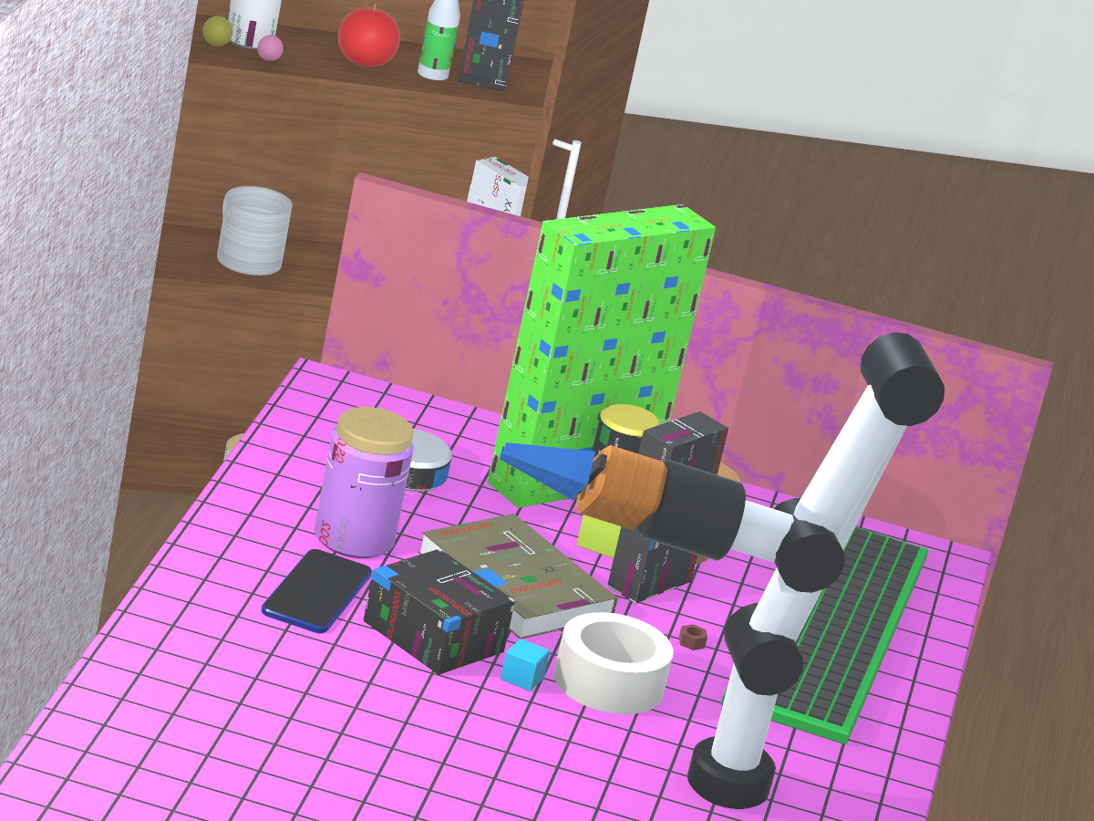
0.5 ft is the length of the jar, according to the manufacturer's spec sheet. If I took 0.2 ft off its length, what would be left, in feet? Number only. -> 0.3
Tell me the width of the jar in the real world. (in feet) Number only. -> 0.3
